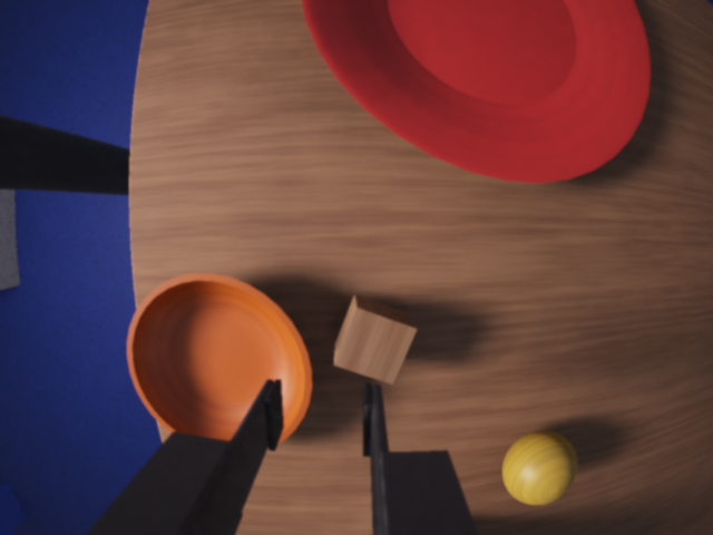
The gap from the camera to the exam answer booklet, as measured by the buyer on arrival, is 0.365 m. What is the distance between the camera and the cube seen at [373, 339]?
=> 0.144 m
